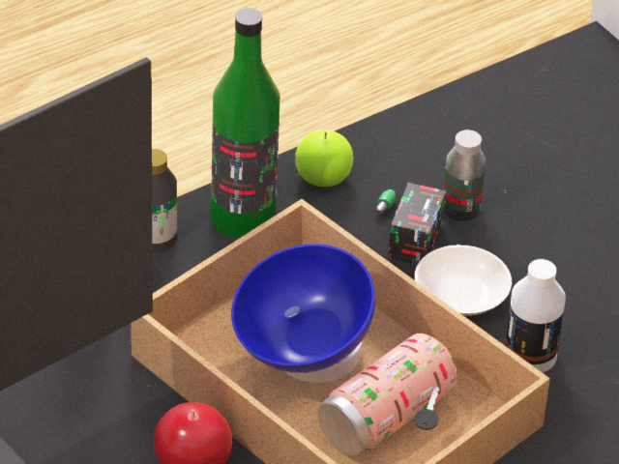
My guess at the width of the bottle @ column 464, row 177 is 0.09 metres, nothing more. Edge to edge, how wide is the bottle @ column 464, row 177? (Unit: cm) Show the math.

Distance ≈ 301.2 cm
Opposite edges: (444, 173), (484, 177)
Size in the image = √((484 − 444)² + (177 − 173)²) = 40 px
Focal length ≈ 2590 px
True size = distance × size in the image ÷ focal length = 301.2 × 40 ÷ 2590 = 4.7 cm
